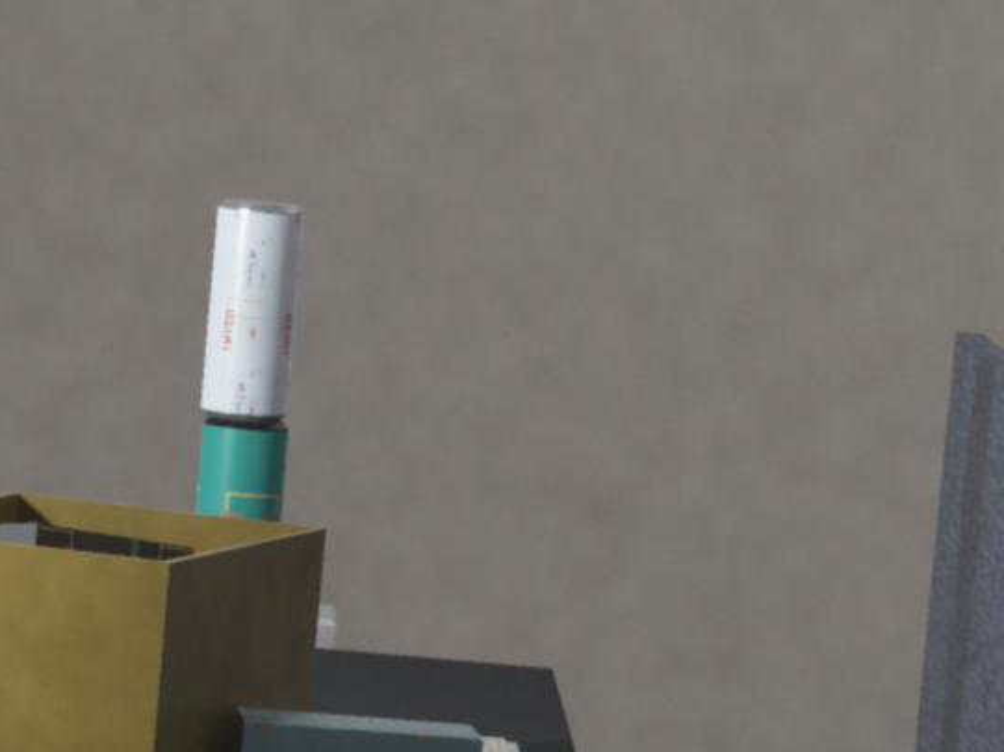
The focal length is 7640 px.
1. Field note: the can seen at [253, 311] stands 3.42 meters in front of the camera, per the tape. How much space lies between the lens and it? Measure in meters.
That's 3.42 meters.
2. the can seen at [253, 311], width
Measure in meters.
0.04 meters
